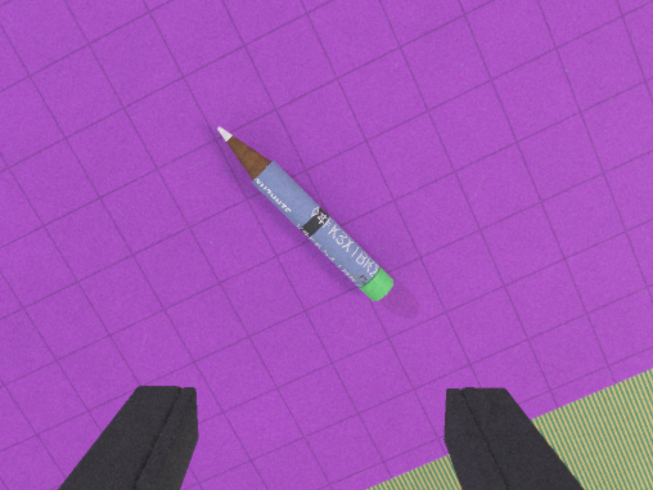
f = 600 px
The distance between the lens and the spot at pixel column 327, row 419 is 343mm.
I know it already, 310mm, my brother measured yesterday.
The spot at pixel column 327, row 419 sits 310mm from the camera.
